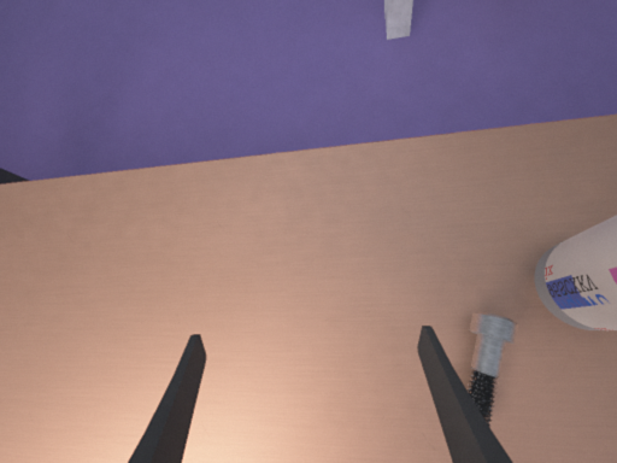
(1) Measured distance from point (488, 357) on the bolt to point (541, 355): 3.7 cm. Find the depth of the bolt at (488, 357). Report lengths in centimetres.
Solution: 17.5 cm.
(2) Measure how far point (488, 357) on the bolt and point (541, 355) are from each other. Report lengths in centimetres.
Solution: 3.7 cm.
